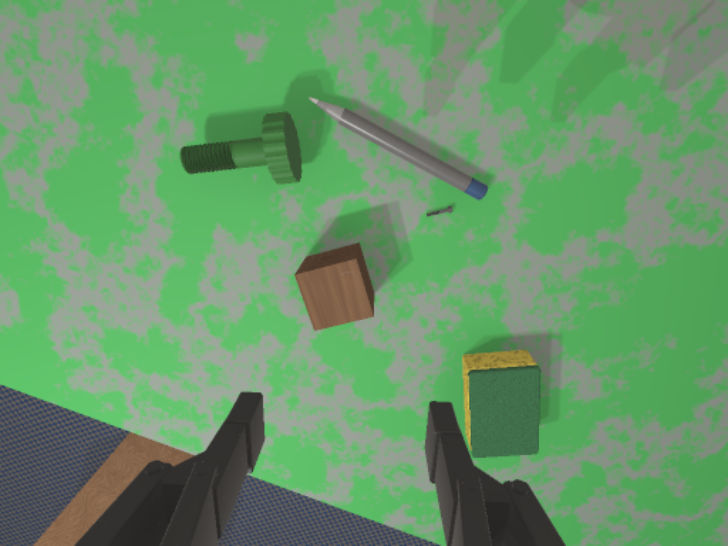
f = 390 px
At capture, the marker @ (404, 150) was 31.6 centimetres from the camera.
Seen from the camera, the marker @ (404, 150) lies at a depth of 31.6 centimetres.
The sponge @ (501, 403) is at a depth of 36.4 centimetres.
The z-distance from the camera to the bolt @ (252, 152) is 29.9 centimetres.
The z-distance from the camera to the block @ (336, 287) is 31.6 centimetres.
